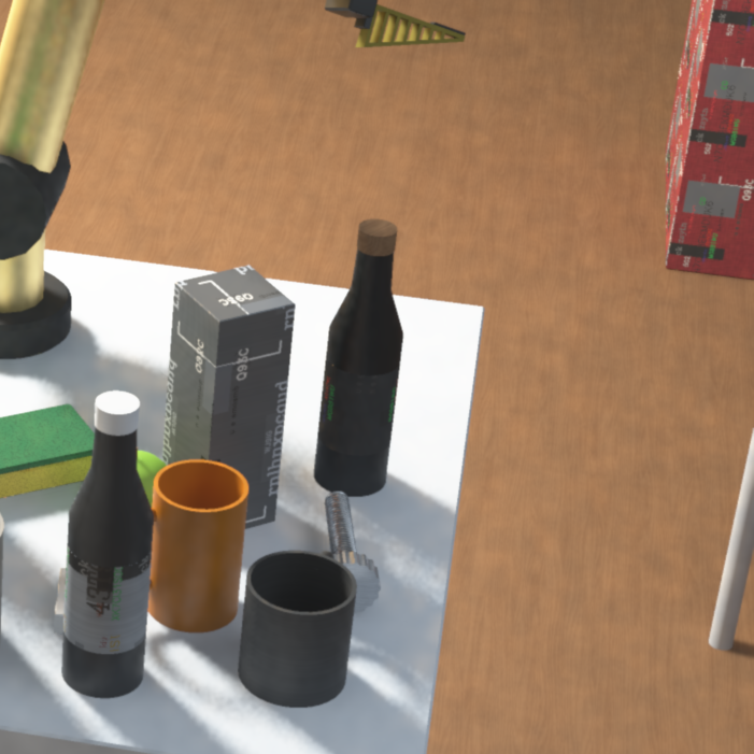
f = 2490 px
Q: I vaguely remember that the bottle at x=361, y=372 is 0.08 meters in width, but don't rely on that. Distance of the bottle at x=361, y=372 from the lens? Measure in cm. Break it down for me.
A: Actual span ≈ 5.8 cm
Endpoints: (326, 353), (400, 362)
Apparent span = √((400 − 326)² + (362 − 353)²) = 75 px
Distance from the camera = focal length × actual span / apparent span = 2490 × 5.8 / 75 = 192.6 cm
